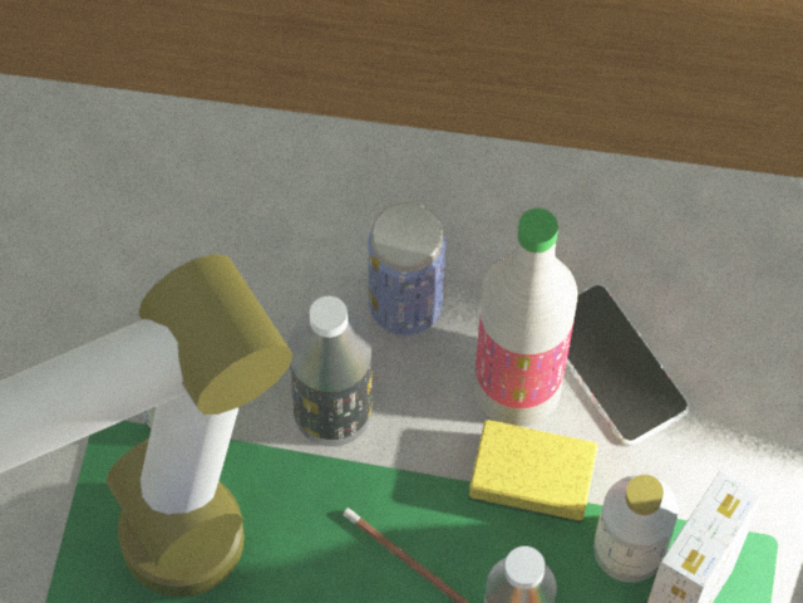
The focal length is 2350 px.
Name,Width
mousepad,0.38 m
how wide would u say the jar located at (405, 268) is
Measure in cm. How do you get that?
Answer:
Depth ≈ 198.0 cm
Edges: (368, 268), (443, 268)
Apparent size = 443 - 368 = 75 px
Actual size = depth · apparent size / focal length = 198.0 · 75 / 2350 = 6.3 cm
